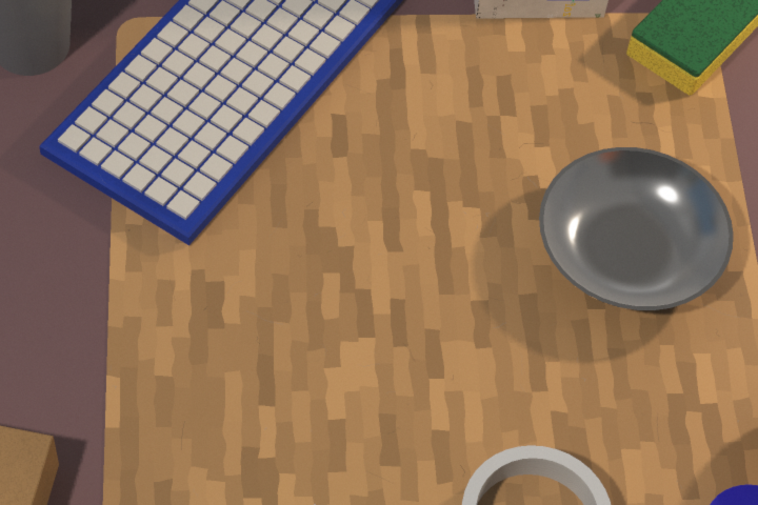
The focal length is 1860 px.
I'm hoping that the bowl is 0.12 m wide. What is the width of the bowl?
0.13 m

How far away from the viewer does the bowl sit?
1.28 m

